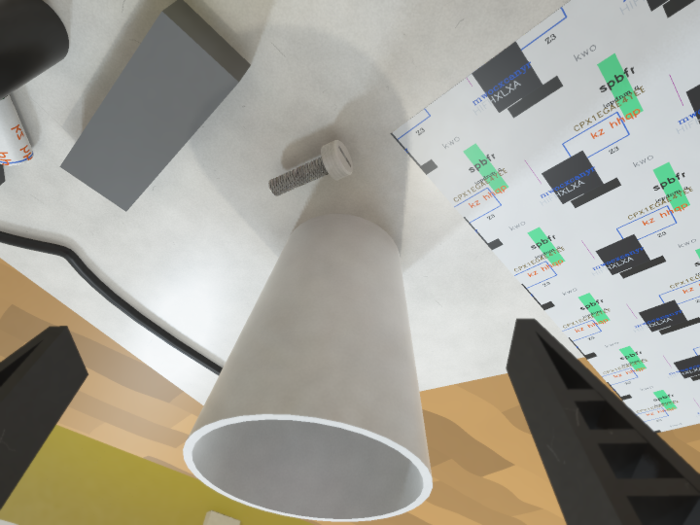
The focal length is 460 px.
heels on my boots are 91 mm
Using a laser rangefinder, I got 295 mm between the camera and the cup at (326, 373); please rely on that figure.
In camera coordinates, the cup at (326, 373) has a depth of 295 mm.
